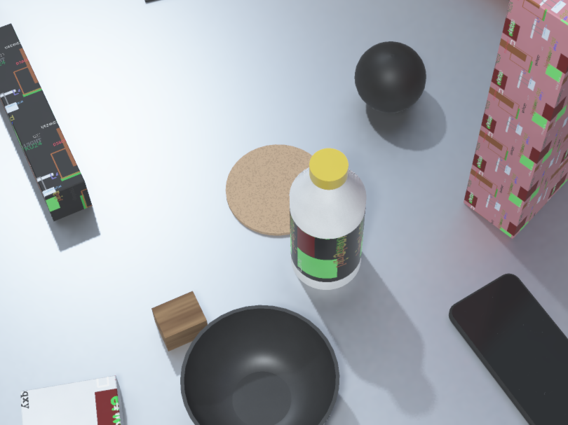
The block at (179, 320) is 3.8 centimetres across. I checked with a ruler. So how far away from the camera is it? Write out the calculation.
Real size ≈ 3.8 cm (as stated)
Endpoints: (159, 330), (202, 311)
Apparent size = √((202 - 159)² + (330 - 311)²) = 47 px
Focal length ≈ 1170 px
Depth = focal length × real size / apparent size = 1170 × 3.8 / 47 = 94.6 cm
